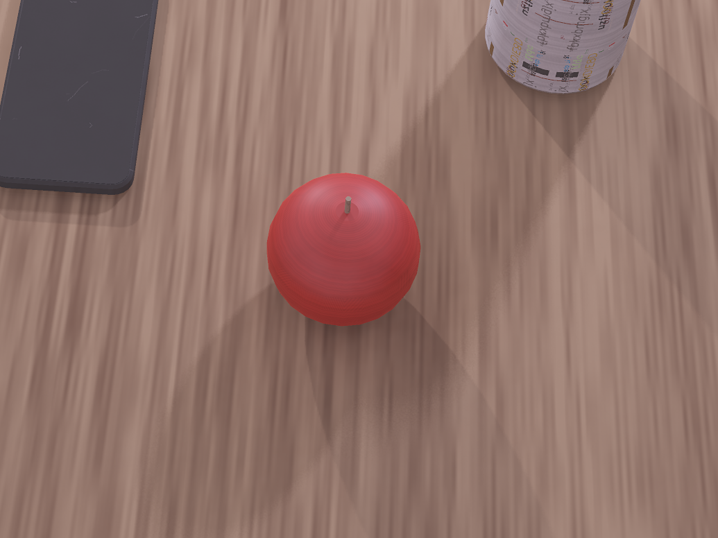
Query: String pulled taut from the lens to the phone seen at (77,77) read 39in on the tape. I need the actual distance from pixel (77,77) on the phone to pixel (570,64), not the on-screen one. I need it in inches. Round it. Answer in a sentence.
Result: Pixel (77,77) on the phone and pixel (570,64) are 13in apart.
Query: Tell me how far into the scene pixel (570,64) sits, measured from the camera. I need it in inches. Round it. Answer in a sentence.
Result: The camera depth at pixel (570,64) is 39in.
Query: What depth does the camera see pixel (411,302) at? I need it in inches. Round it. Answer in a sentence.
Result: Pixel (411,302) is at a depth of 37in.
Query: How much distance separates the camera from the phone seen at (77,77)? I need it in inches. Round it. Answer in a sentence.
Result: Seen from the camera, the phone seen at (77,77) lies at a depth of 39in.
